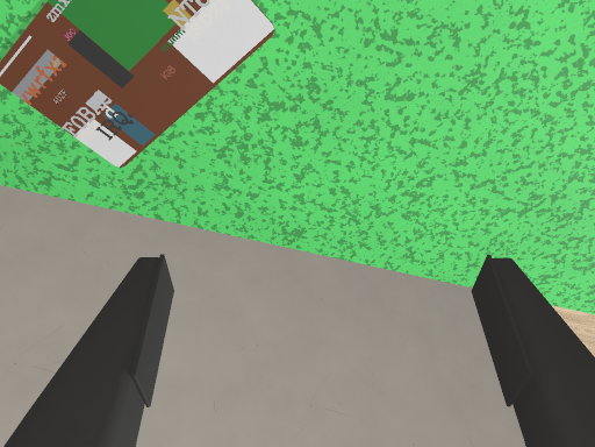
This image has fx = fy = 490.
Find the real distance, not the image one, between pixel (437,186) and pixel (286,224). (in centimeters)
6.7 cm or so.
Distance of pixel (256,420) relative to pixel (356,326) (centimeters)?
Around 19.5 cm, point to point.
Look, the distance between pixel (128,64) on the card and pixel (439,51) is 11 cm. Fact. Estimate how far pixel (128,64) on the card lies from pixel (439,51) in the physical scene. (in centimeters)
It comes to 11 cm.
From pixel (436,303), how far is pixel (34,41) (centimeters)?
Straight line: 69.9 cm.
